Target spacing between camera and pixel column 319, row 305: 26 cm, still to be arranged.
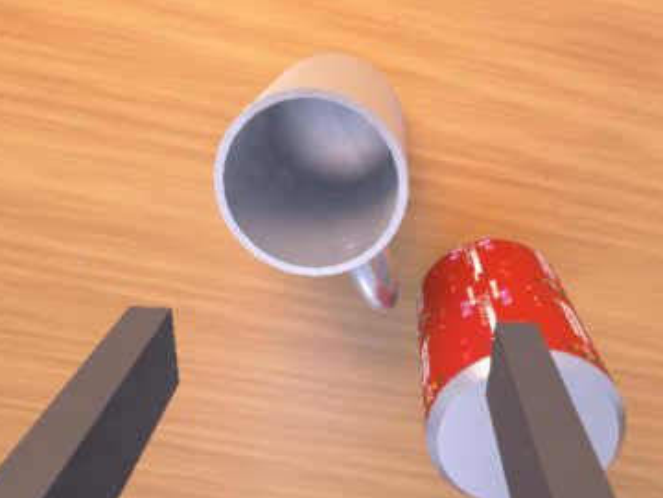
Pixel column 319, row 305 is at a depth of 34 cm.
